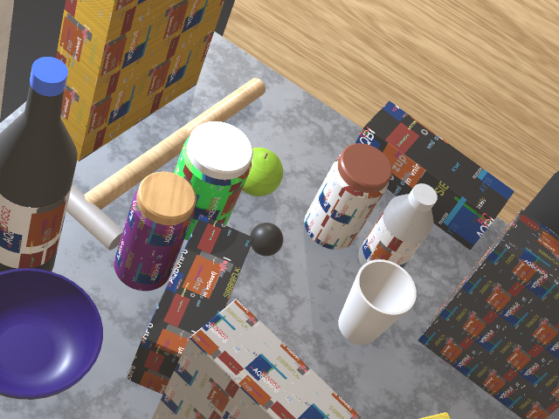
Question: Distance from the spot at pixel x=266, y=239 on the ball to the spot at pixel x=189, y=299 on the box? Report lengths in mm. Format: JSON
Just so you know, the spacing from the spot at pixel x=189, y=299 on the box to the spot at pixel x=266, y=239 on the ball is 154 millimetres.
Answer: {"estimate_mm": 154}

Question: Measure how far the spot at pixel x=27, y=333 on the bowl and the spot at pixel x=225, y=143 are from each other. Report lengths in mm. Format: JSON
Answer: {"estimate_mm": 258}

